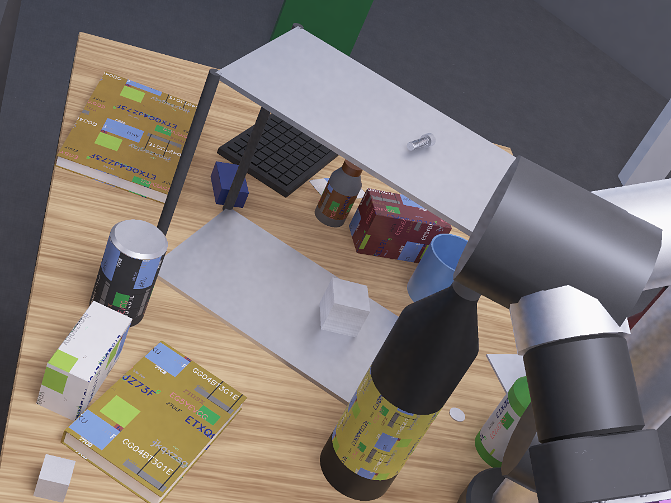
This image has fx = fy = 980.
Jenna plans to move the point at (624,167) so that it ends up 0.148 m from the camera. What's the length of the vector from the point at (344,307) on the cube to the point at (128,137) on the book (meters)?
0.422
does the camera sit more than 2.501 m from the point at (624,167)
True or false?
true
